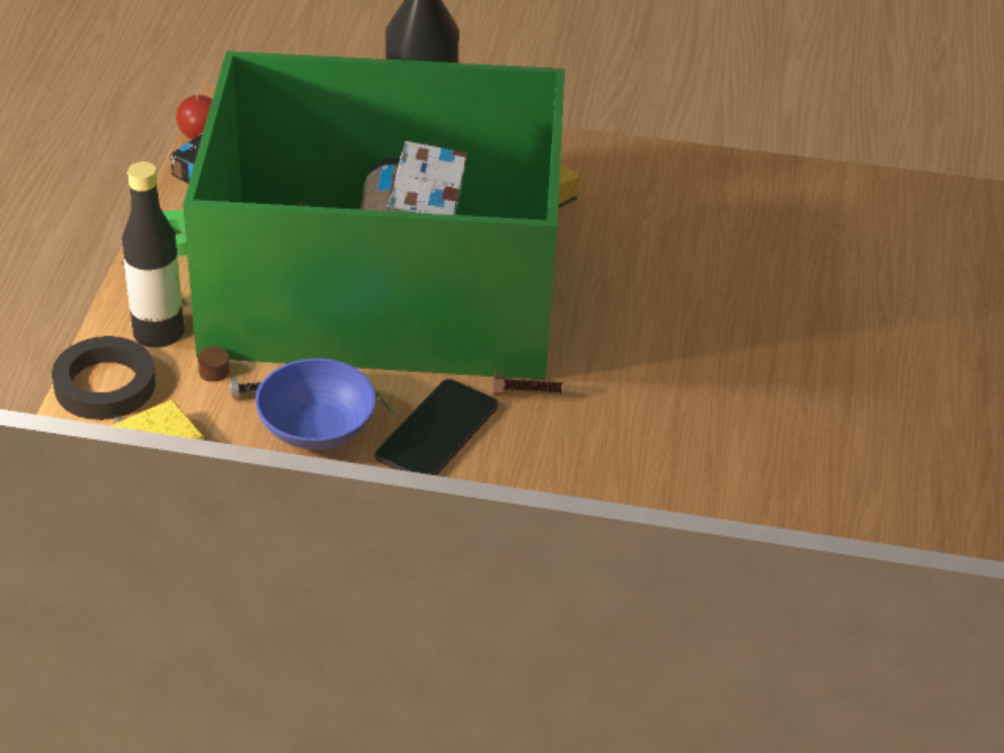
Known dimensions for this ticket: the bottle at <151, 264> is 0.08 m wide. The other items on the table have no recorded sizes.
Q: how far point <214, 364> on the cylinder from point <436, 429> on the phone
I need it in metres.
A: 0.37
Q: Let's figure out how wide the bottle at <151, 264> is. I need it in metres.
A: 0.08
